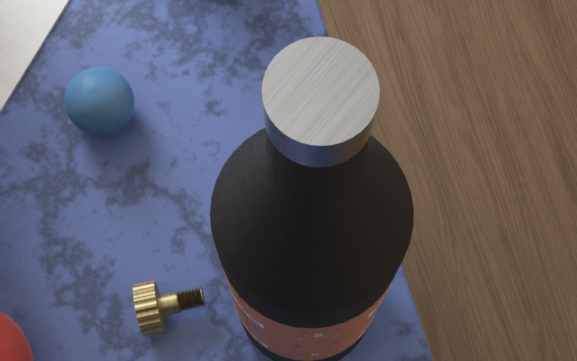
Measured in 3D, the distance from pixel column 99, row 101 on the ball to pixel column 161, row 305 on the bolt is 119 mm.
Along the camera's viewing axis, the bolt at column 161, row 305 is 501 mm out.
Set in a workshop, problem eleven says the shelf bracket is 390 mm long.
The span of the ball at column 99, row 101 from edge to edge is 39 mm.
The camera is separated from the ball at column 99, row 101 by 518 mm.
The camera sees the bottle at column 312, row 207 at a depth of 282 mm.
